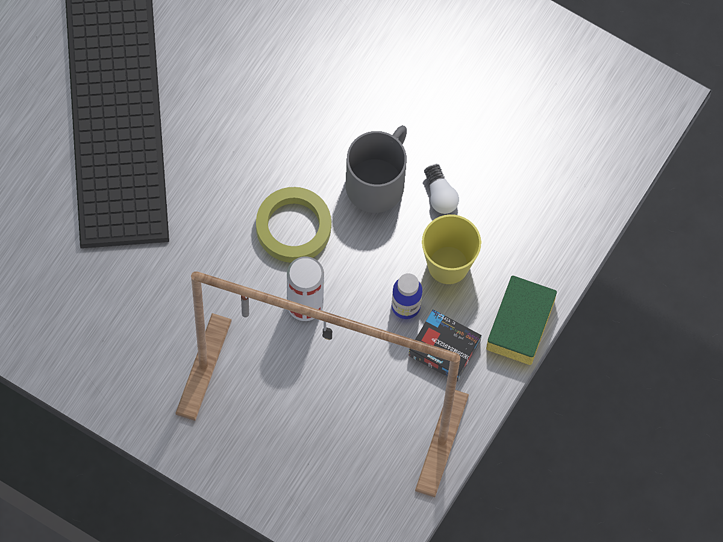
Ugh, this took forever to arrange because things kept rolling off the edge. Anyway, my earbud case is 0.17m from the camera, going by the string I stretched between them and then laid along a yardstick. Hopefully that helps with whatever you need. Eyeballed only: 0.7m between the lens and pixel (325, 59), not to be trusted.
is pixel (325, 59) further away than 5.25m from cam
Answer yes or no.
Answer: no
